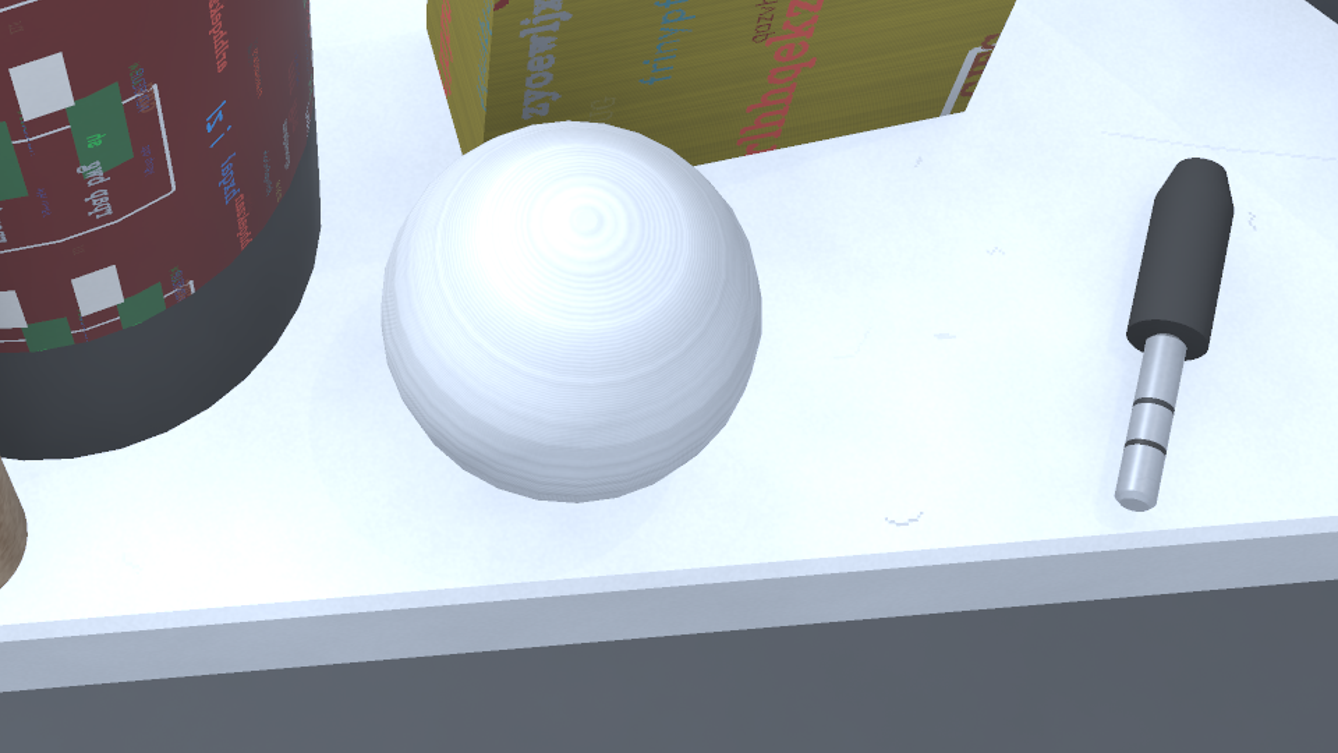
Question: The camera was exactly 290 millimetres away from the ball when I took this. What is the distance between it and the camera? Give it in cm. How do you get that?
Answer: Depth = 29.0 cm (as stated)
So the depth is 29.0 cm.
